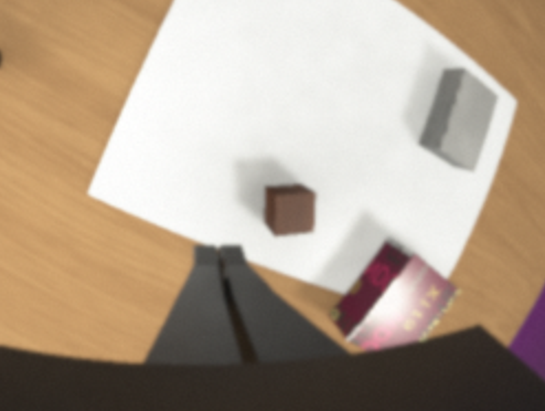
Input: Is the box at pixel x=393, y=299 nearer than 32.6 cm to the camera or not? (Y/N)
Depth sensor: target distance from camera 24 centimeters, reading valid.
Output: Y
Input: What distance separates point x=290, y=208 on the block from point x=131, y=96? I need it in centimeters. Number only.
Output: 11
